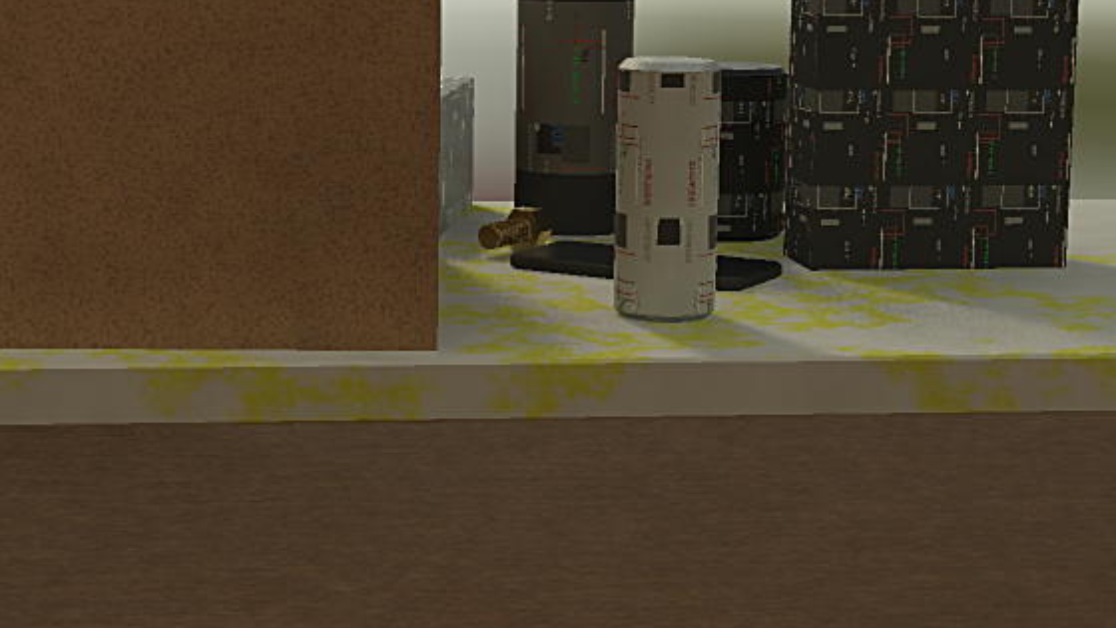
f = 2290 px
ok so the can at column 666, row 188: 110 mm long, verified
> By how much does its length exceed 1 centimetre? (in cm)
10 centimetres
